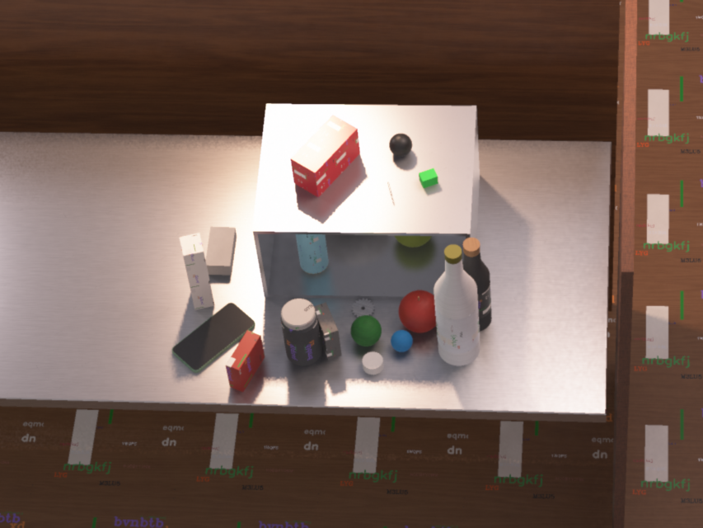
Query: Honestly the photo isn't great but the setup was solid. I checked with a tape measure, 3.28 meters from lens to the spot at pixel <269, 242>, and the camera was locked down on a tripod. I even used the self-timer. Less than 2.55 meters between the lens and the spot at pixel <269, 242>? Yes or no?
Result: no
